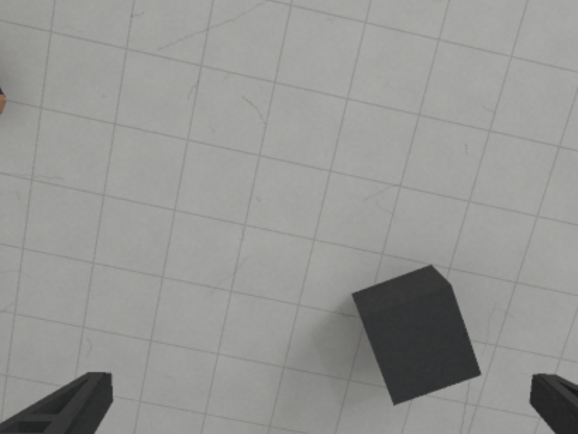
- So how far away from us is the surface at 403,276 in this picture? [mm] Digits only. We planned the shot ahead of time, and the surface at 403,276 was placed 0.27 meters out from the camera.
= 270
